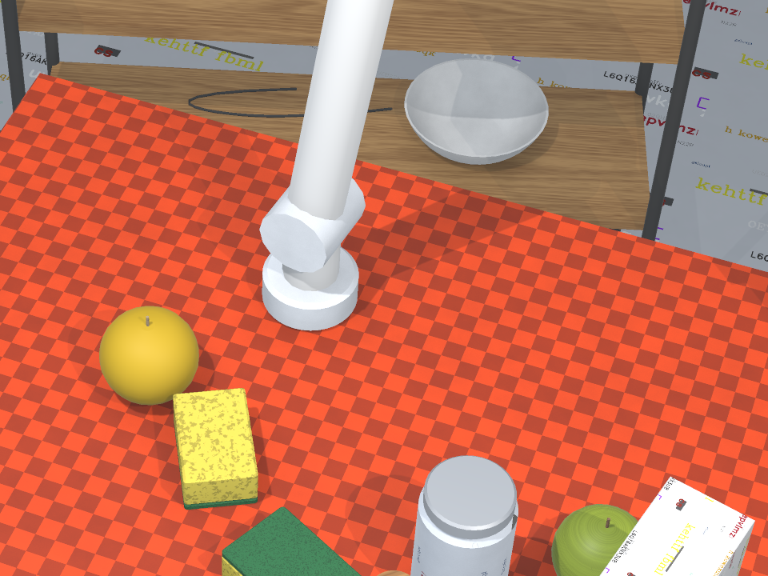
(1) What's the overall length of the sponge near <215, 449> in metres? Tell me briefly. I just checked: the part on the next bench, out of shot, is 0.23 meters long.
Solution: I'd say 0.1 meters.
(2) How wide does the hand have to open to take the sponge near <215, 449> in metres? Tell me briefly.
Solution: I'd estimate 0.06 meters.
